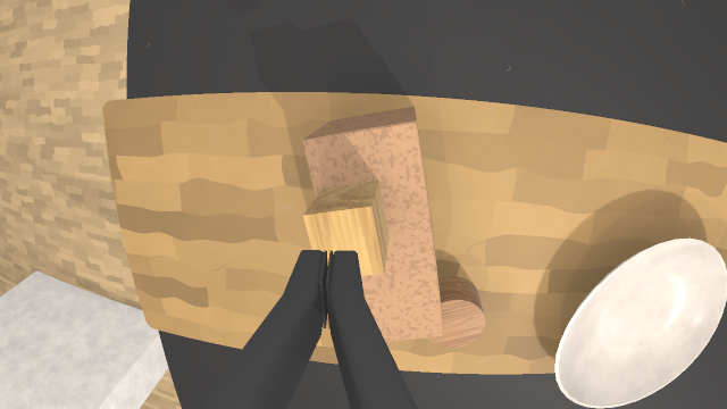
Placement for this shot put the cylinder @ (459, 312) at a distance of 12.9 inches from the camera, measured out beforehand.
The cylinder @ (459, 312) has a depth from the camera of 12.9 inches.
